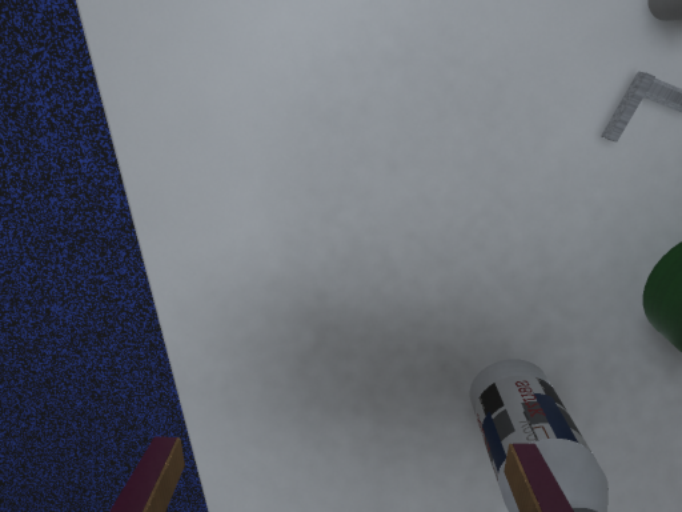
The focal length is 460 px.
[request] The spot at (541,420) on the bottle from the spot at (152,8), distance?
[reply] ~265mm
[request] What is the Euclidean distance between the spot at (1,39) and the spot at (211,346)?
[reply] Just about 849mm.
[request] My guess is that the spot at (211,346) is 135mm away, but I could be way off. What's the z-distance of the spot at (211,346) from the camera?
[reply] It's about 273mm away.
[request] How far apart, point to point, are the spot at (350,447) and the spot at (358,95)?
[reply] Somewhere around 221mm.
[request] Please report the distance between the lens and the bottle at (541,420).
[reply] Somewhere near 225mm.
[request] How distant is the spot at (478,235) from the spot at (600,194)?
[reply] That's roughly 62mm.
